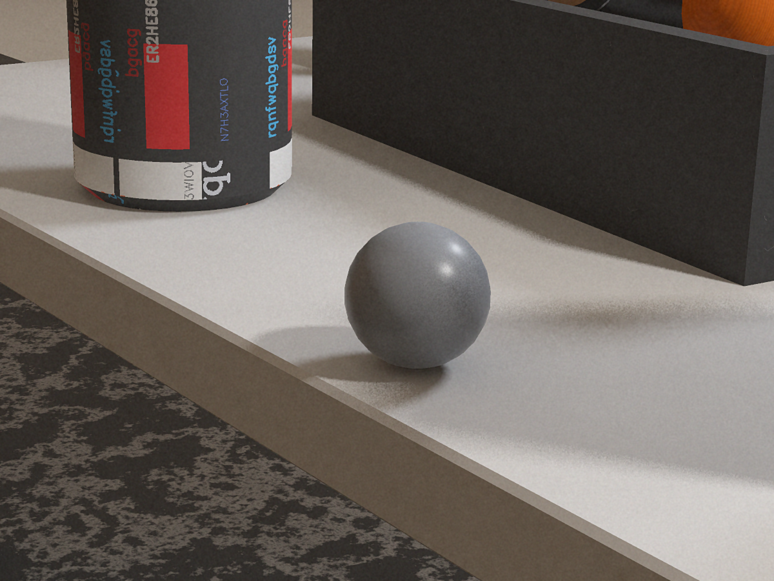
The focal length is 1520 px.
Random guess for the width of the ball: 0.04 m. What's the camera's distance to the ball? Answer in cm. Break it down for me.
Actual span ≈ 3.9 cm
Edges: (344, 295), (490, 295)
Apparent span = 490 − 344 = 146 px
Depth = focal length × actual span ÷ apparent span = 1520 × 3.9 ÷ 146 = 40.6 cm
